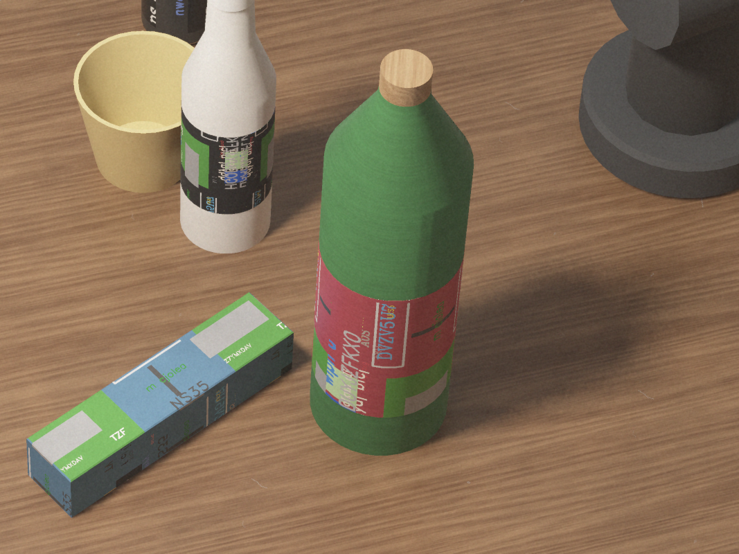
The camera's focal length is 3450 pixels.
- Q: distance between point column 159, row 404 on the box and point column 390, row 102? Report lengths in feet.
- 0.9 feet
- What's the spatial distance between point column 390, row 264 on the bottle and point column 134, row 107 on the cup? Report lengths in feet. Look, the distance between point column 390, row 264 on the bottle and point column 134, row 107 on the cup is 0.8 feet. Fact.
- 0.8 feet
